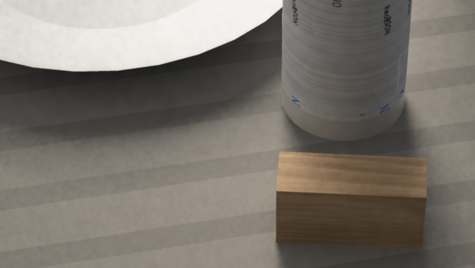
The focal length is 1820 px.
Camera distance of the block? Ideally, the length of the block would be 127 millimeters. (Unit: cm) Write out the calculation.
Actual size: about 7.7 cm
Edge pixels: (276, 197), (425, 203)
Size in pixels = sqrt((425 - 276)^2 + (203 - 197)^2) = 149 px
Depth = focal length * actual size / size in pixels = 1820 * 7.7 / 149 = 94.1 cm
